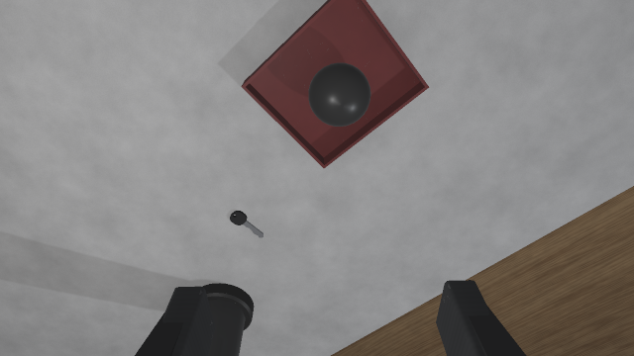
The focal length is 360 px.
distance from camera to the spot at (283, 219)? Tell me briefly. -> 43.7 cm from the camera.
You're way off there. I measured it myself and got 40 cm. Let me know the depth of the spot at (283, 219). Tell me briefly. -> Based on your figure, 40 cm.
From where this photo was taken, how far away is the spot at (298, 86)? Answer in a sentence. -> The camera is 32.2 cm from the spot at (298, 86).
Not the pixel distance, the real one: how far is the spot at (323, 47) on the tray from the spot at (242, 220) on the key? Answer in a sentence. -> It comes to 20.1 cm.
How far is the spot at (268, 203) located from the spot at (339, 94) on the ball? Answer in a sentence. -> It comes to 16.2 cm.
